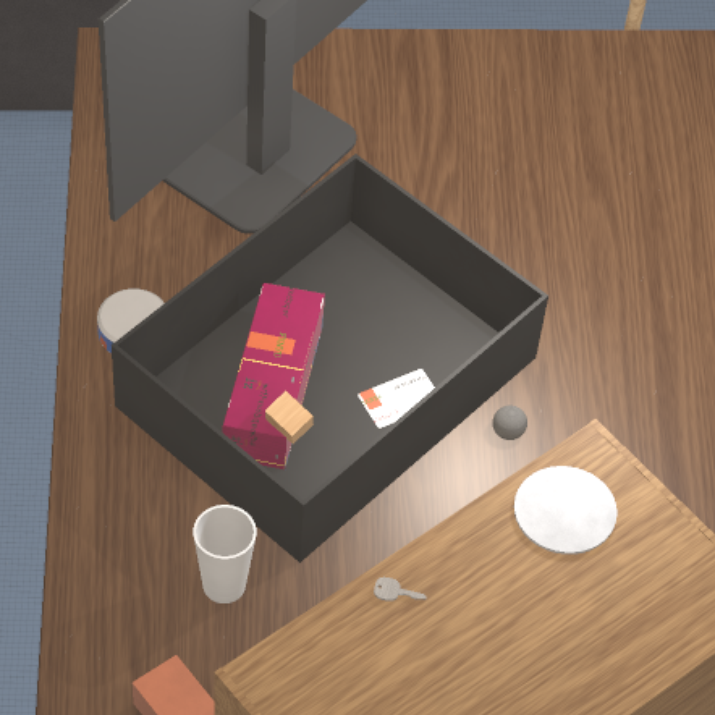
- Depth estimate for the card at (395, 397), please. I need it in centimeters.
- 262cm
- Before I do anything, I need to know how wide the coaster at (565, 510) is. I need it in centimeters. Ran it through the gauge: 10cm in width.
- 10cm
